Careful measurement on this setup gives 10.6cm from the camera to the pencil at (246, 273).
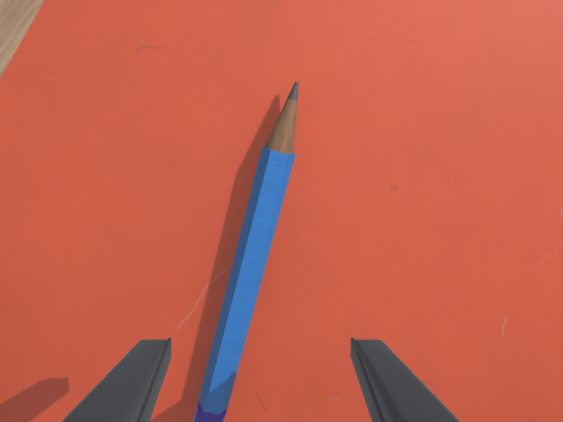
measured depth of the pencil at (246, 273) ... 10.6cm
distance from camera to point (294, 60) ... 10.1cm
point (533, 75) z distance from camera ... 10.3cm
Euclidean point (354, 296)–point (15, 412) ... 8.8cm
